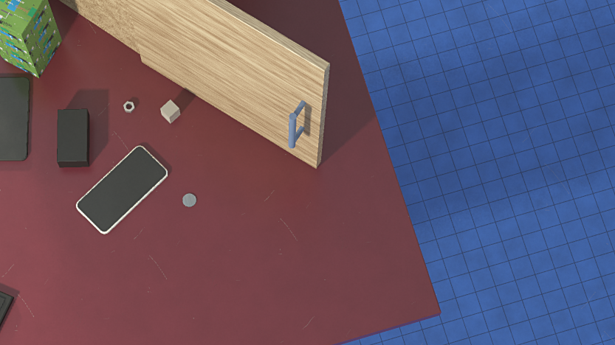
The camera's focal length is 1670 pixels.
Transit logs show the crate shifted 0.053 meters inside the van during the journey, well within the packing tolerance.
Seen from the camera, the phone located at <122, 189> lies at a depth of 2.66 meters.
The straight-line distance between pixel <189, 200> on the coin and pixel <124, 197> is 0.1 meters.
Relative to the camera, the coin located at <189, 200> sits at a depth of 2.67 meters.
